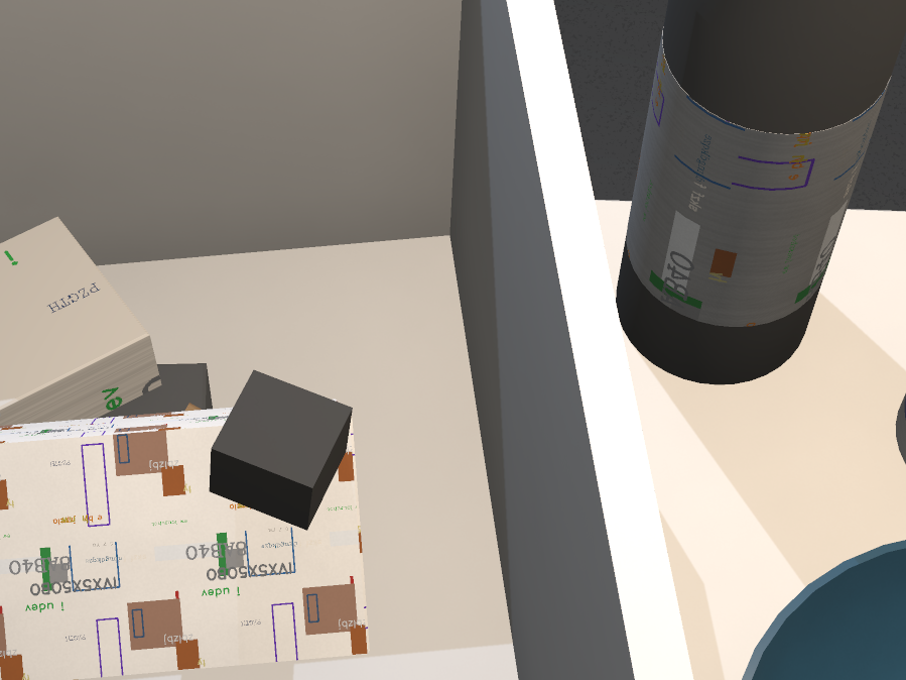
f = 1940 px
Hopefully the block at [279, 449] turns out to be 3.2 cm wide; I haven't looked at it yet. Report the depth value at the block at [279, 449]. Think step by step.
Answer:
Actual size ≈ 3.5 cm
Edges: (222, 426), (336, 471)
Size in pixels = √((336 − 222)² + (471 − 426)²) = 123 px
Distance from the camera = focal length × actual size / size in pixels = 1940 × 3.5 / 123 = 55.2 cm
